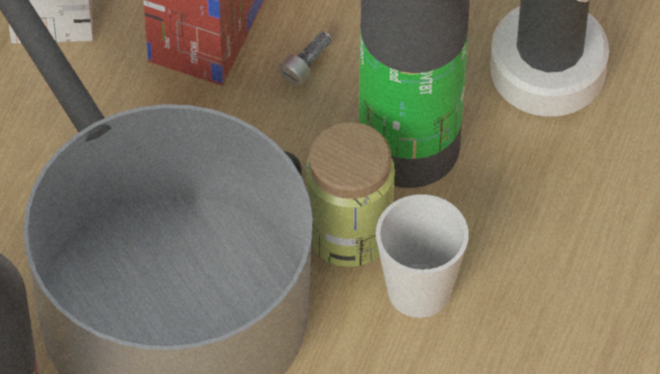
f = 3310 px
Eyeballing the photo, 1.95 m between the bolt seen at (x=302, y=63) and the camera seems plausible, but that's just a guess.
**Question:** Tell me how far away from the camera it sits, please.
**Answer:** Approx. 2.48 m.

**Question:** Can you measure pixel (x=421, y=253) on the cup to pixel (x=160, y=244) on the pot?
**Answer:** Approx. 0.19 m.

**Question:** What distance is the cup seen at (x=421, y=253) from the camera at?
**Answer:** Approx. 2.4 m.

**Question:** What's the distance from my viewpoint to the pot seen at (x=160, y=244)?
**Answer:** Approx. 2.42 m.

